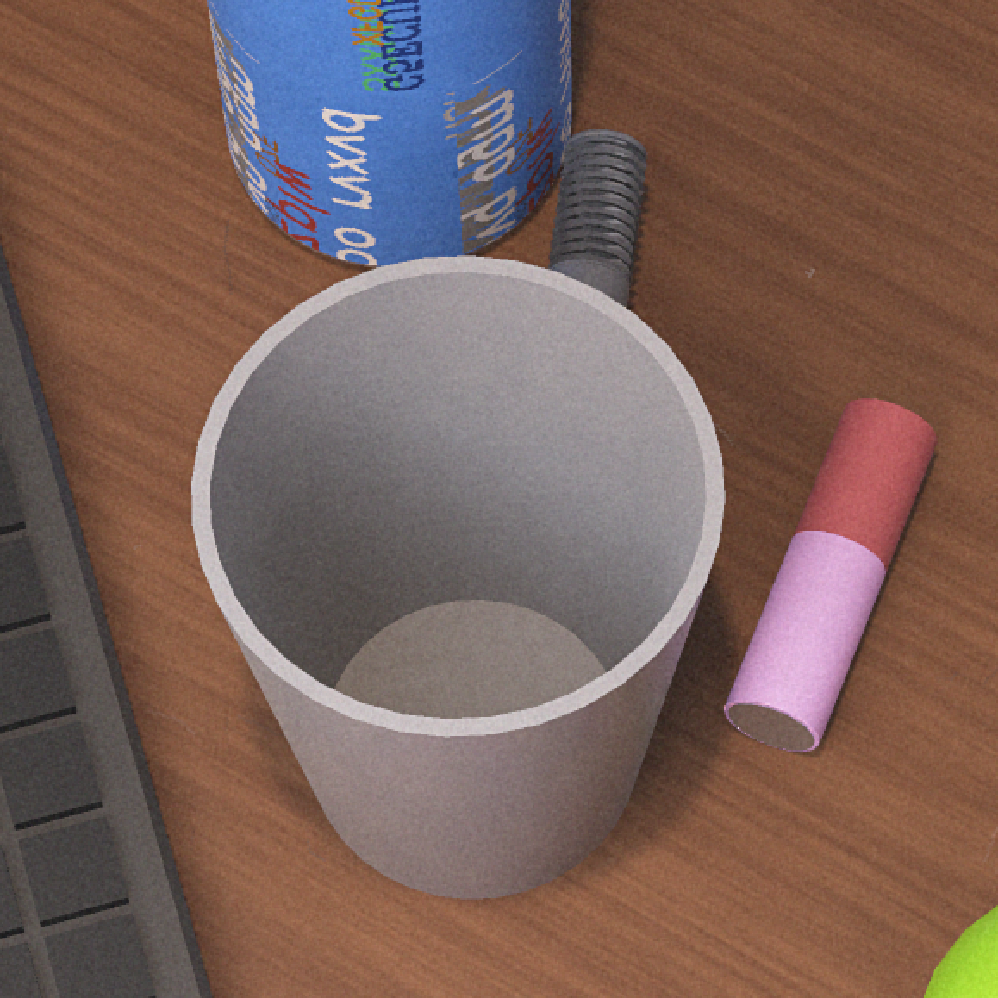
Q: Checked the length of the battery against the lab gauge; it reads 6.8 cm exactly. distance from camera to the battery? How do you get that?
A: True size = 6.8 cm (from the question)
Endpoints: (765, 741), (899, 407)
Size in pixels = √((899 - 765)² + (741 - 407)²) = 360 px
Focal length ≈ 4690 px
Distance from the camera = focal length × true size / size in pixels = 4690 × 6.8 / 360 = 88.6 cm
